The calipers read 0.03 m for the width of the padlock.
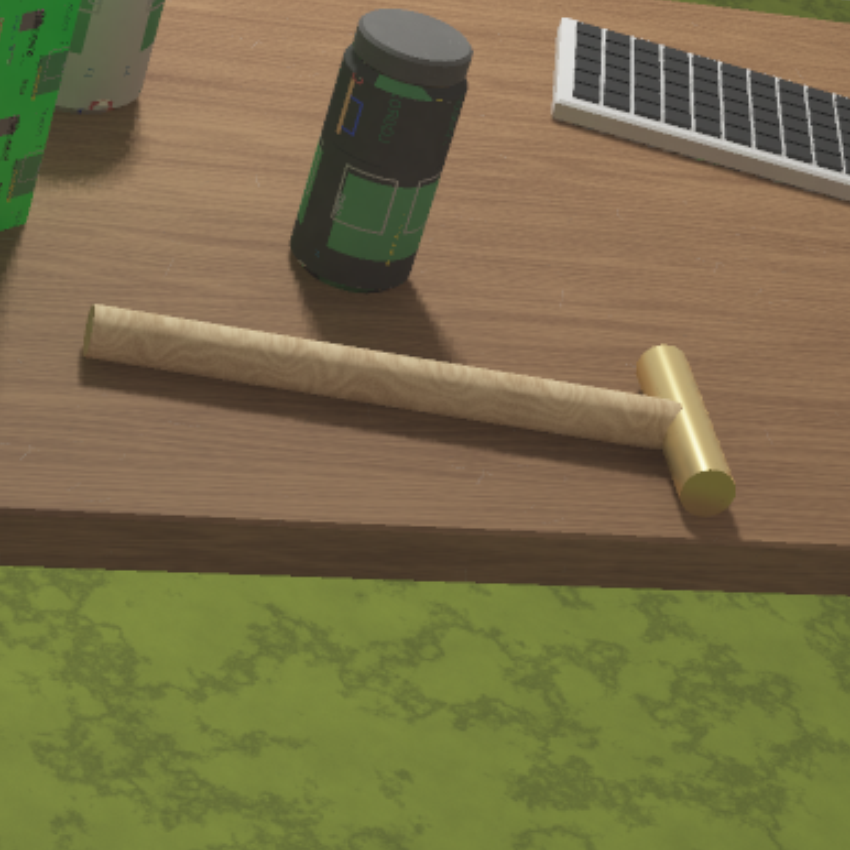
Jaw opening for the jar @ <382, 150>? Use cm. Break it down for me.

Distance ≈ 143.0 cm
Opposite edges: (322, 134), (440, 168)
Size in the image = sqrt((440 - 322)^2 + (168 - 134)^2) = 123 px
Focal length ≈ 2880 px
Actual size = distance * size in the image / focal length = 143.0 * 123 / 2880 = 6.1 cm
